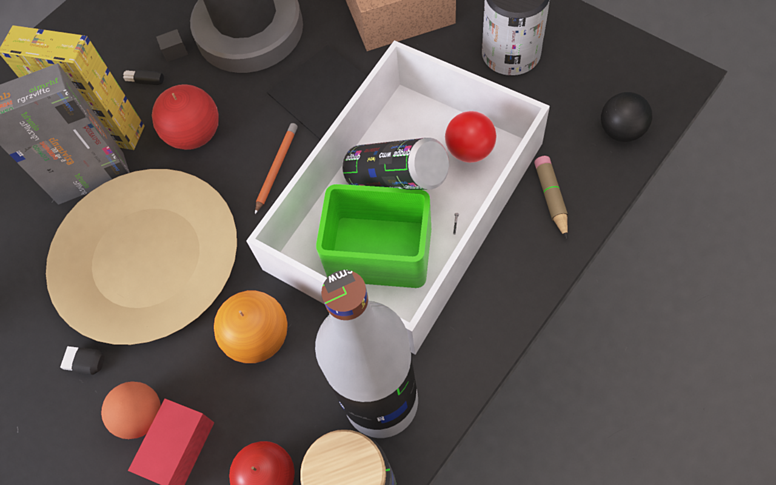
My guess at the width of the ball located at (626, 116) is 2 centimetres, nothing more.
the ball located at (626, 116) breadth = 5.5 centimetres
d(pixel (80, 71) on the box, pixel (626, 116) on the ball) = 59.7 centimetres
